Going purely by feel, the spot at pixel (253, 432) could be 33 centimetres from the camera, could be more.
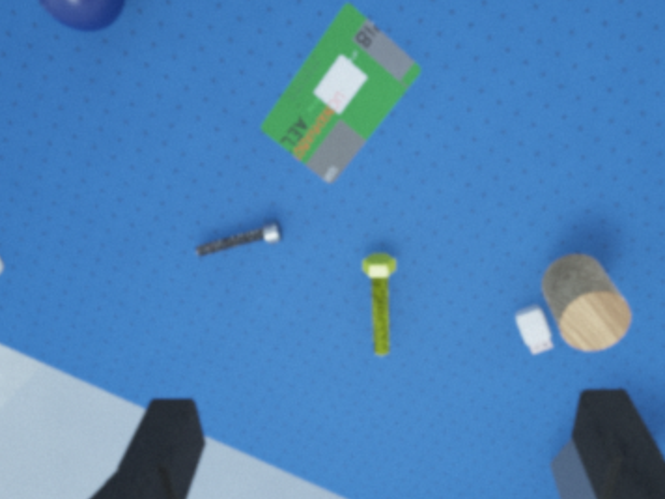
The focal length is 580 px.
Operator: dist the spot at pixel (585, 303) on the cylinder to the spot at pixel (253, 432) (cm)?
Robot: 27 centimetres
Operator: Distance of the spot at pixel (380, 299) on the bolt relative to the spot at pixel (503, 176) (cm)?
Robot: 11 centimetres
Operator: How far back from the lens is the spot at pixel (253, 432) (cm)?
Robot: 45 centimetres
